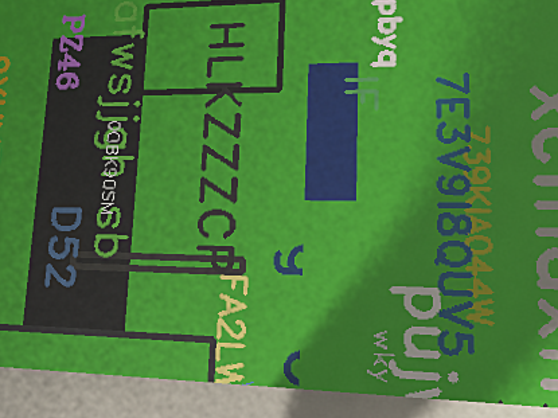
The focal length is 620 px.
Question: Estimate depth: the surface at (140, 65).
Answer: Approx. 11.1 cm.

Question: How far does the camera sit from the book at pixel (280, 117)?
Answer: Approx. 10.5 cm.

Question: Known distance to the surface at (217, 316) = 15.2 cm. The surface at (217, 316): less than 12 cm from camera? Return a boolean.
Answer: False

